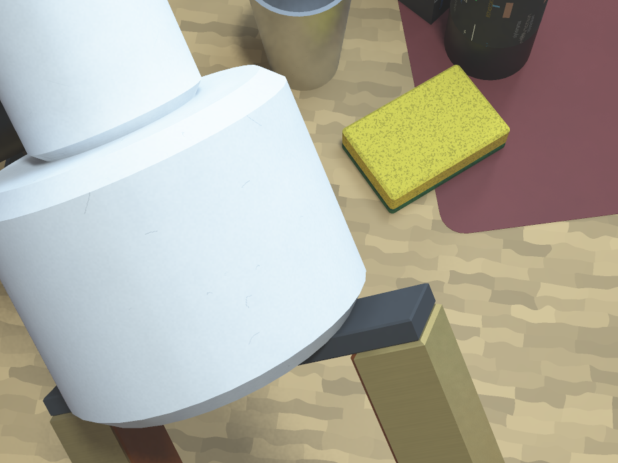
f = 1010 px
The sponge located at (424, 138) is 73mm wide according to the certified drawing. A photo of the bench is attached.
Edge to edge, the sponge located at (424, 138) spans 73mm.
